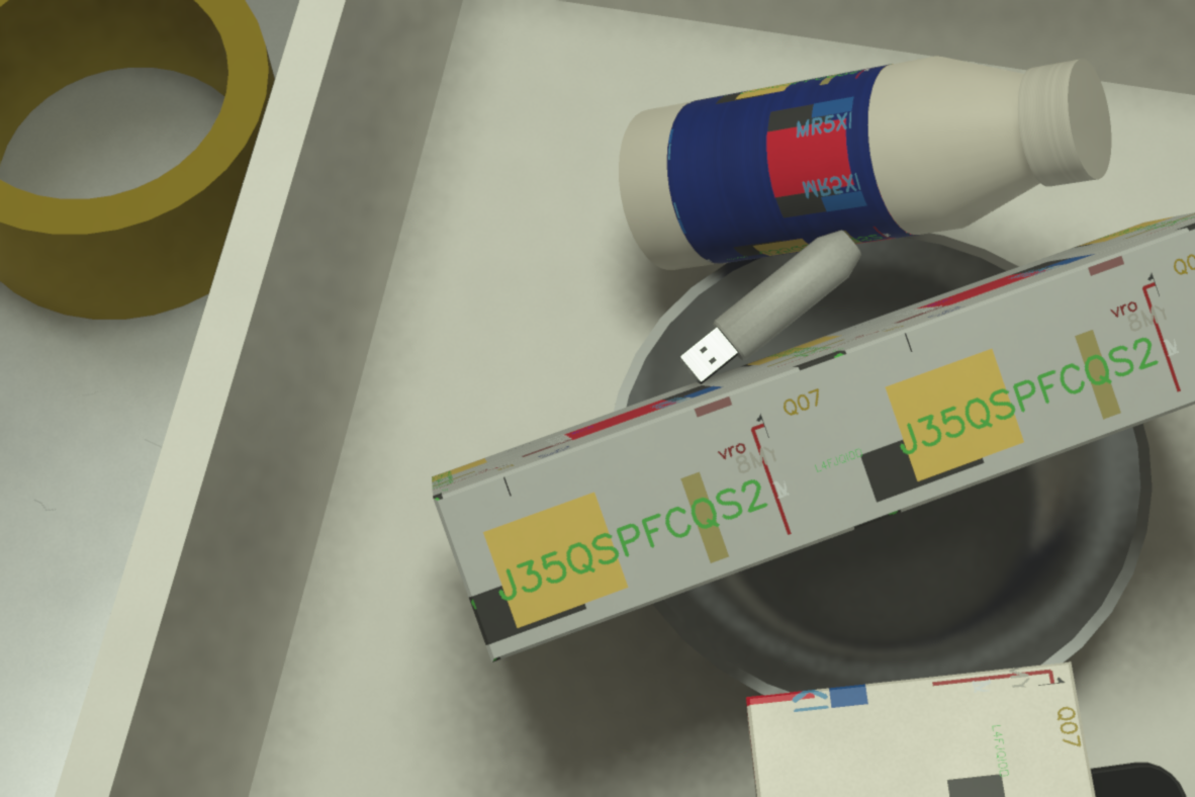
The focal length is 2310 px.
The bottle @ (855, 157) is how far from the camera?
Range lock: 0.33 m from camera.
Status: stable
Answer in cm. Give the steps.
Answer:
Distance ≈ 33.0 cm (your figure)
Answer: 33.0 cm
